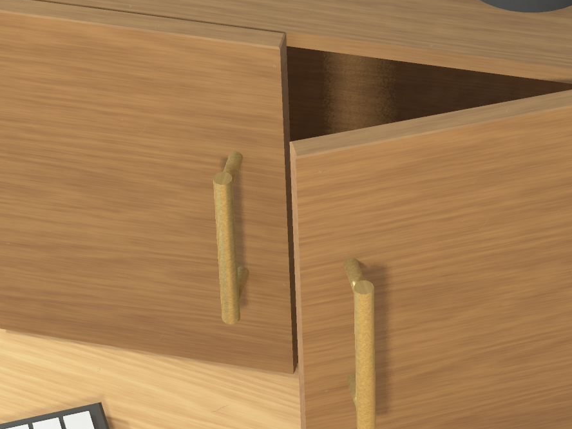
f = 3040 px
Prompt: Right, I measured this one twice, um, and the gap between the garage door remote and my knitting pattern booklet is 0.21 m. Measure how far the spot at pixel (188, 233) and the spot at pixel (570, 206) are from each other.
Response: about 0.24 m

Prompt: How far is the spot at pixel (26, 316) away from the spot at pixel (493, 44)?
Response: about 0.38 m

